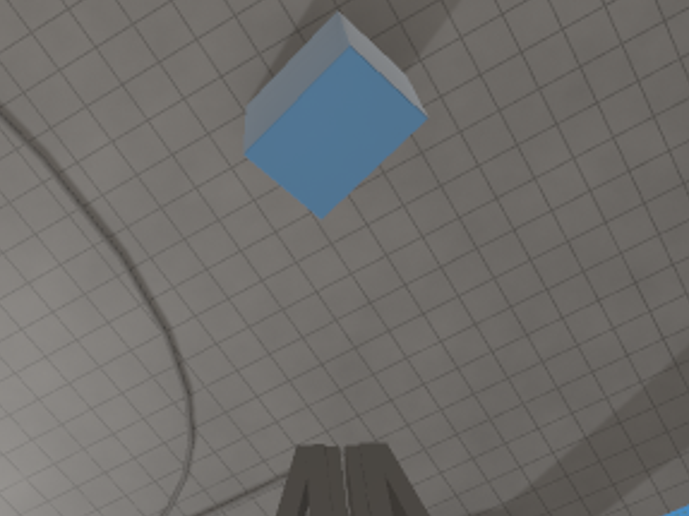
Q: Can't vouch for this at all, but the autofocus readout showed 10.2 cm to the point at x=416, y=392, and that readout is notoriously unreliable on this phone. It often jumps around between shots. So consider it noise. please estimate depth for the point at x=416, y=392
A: 55 cm.
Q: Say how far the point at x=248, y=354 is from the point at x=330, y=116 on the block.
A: 19.9 cm.
